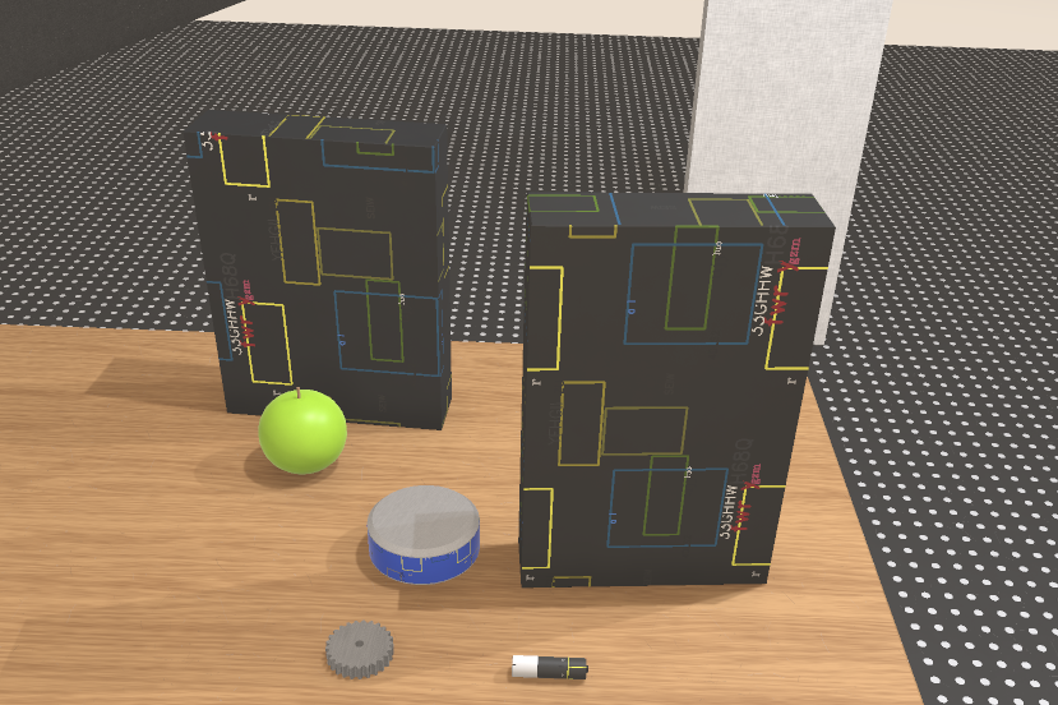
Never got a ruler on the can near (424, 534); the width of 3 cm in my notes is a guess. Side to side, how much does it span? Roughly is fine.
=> 8 cm wide.
